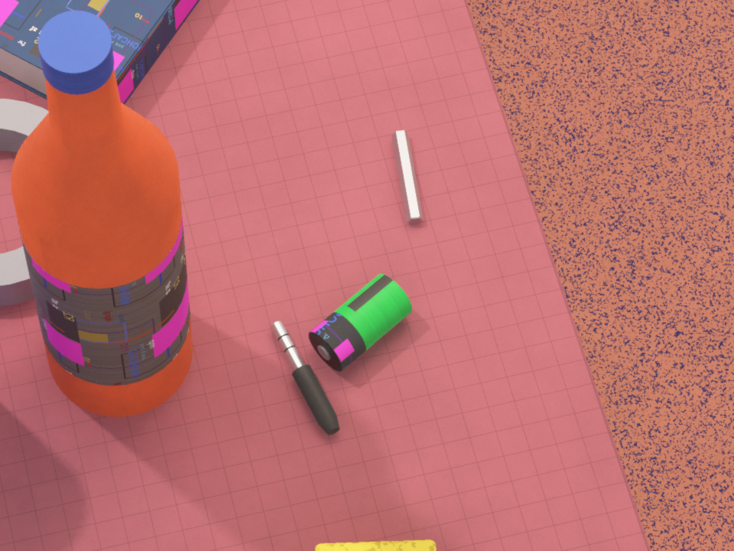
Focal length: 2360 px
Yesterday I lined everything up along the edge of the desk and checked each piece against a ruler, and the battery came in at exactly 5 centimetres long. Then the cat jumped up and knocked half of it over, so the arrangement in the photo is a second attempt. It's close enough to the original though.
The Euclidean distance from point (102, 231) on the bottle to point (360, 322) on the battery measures 19 centimetres.
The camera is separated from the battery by 110 centimetres.
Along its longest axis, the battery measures 5 centimetres.
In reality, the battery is 2 centimetres wide.
